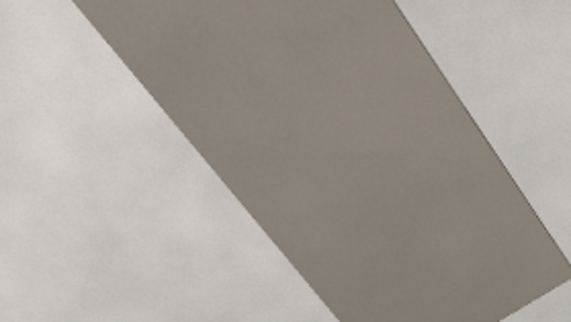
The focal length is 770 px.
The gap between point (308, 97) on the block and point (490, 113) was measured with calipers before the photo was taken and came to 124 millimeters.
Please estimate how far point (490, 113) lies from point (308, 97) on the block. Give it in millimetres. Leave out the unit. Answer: 124
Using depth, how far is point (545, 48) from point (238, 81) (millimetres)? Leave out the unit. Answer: 145
